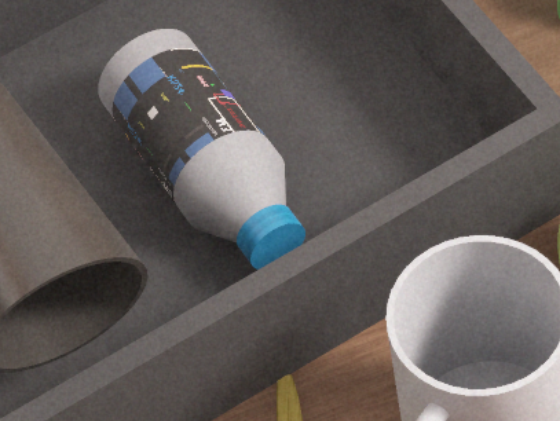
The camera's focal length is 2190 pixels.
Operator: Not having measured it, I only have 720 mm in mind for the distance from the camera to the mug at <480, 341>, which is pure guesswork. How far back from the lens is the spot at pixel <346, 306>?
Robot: 1007 mm
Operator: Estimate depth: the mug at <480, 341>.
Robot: 995 mm
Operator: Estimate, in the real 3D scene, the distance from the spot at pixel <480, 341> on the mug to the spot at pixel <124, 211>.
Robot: 198 mm
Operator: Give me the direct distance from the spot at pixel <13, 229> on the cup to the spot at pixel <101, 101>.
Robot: 199 mm
